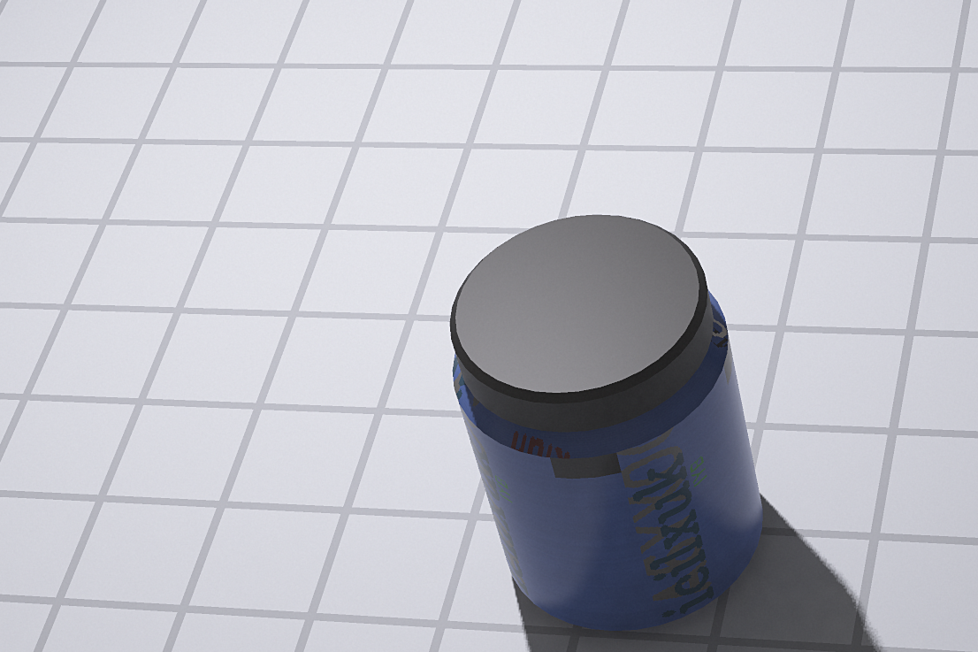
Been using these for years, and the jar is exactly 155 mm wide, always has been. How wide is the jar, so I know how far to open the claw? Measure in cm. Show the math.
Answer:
Real span = 15.5 cm, as given
So the width is 15.5 cm.
